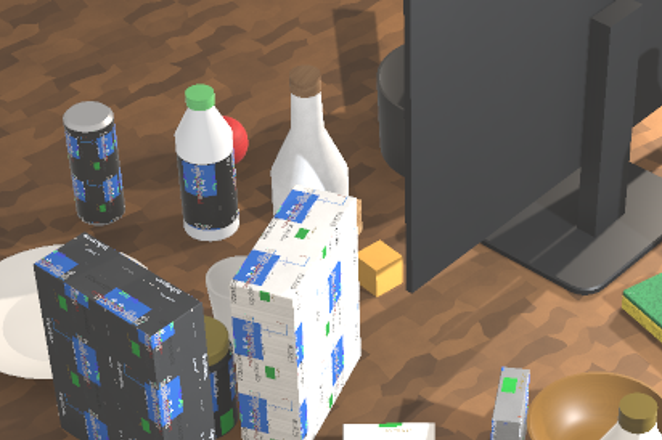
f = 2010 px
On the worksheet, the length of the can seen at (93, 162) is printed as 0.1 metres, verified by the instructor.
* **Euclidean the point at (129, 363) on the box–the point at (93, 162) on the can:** 0.29 metres
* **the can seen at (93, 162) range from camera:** 1.55 metres
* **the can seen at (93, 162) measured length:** 0.1 metres
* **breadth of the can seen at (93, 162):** 0.04 metres
